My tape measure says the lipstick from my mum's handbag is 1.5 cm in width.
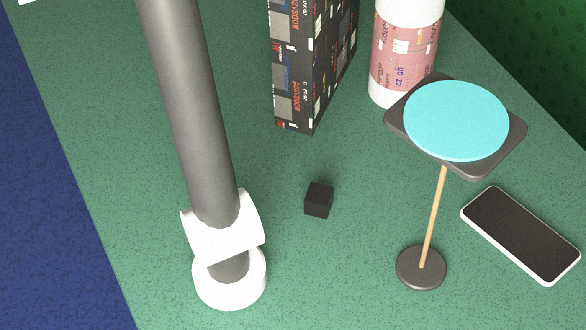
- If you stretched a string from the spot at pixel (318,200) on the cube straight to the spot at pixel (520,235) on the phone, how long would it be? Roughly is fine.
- About 25 cm apart.
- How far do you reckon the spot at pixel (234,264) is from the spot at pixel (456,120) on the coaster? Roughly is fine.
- It comes to 30 cm.
